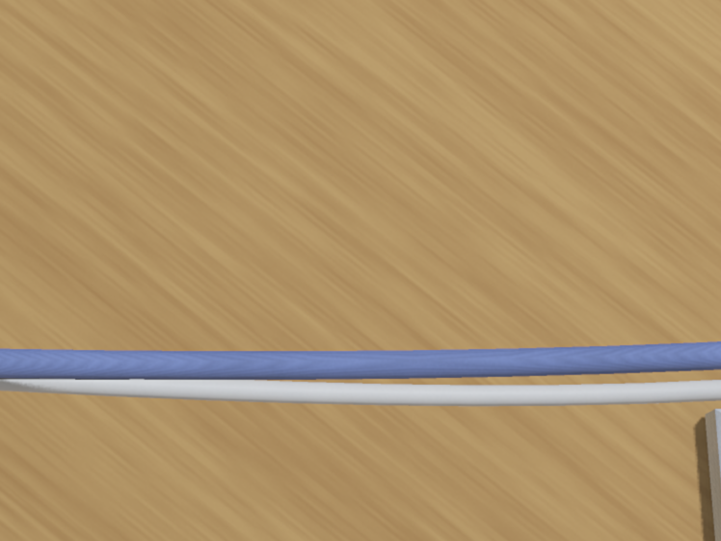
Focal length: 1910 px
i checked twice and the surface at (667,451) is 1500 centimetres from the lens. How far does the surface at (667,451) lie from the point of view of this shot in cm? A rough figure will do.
That 1500 centimetres doesn't fit this picture. I'd estimate 67 centimetres.

